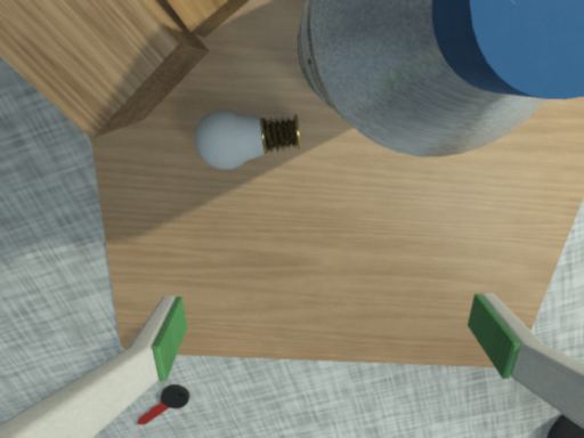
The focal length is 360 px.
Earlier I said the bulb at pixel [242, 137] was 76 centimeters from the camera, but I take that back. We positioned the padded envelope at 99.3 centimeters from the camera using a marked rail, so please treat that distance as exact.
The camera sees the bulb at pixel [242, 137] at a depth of 15.9 centimeters.
